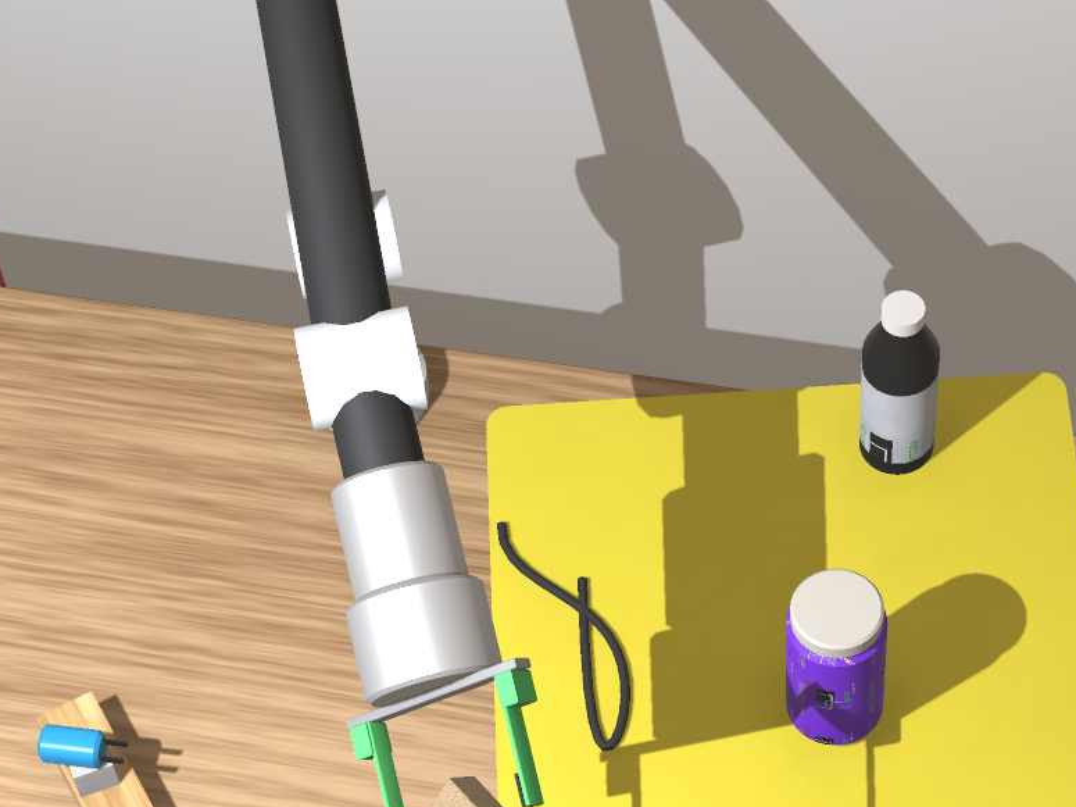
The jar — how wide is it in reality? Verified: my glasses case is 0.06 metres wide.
Approximately 0.07 metres.
